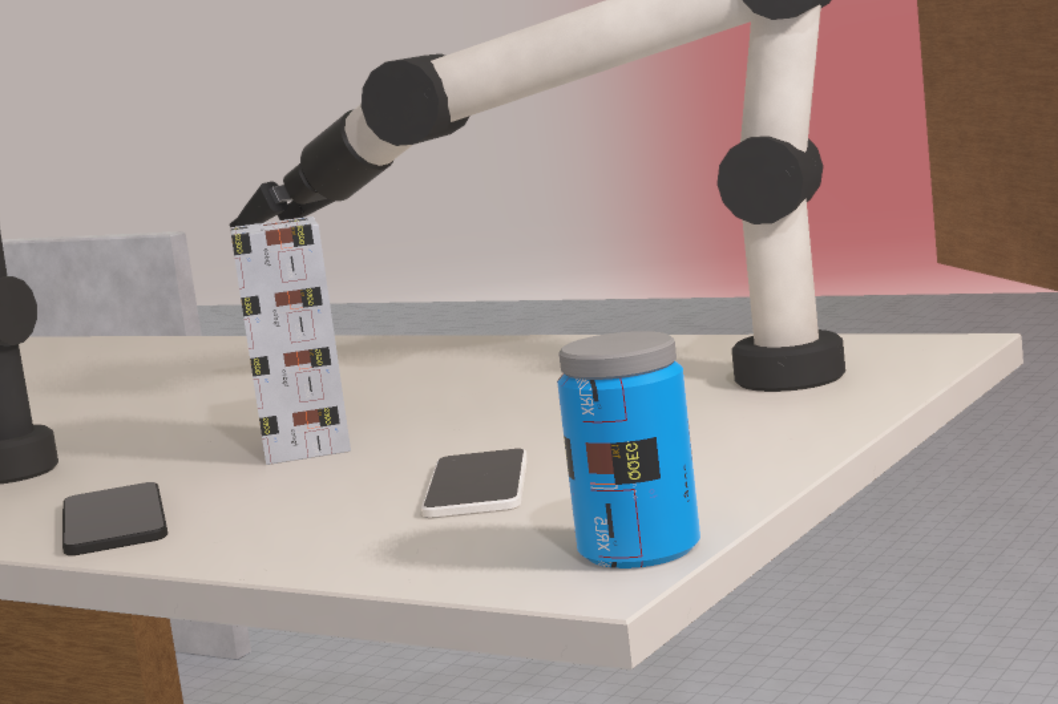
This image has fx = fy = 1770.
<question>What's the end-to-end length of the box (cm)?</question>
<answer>19.6 centimeters</answer>
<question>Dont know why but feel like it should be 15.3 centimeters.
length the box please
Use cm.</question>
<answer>19.6 centimeters</answer>
